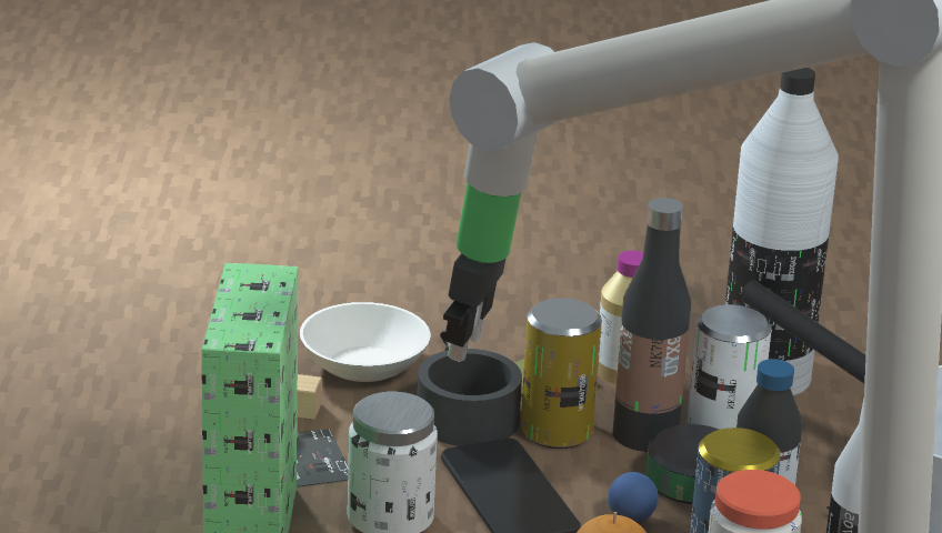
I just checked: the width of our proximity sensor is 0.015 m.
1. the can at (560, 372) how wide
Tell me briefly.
Roughly 0.06 m.
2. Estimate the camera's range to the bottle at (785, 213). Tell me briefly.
Somewhere near 2.16 m.
